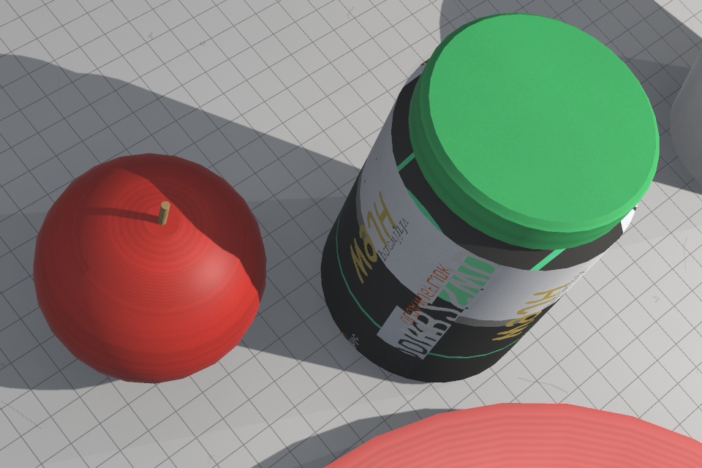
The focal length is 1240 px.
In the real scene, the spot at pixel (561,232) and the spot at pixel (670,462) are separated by 12.9 cm, point to point.
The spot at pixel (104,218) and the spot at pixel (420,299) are 9.5 cm apart.
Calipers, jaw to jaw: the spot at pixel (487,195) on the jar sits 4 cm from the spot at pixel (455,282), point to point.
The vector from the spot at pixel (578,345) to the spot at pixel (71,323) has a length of 18.8 cm.
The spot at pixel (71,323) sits 36.5 cm from the camera.
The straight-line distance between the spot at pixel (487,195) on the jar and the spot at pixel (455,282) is 4 cm.
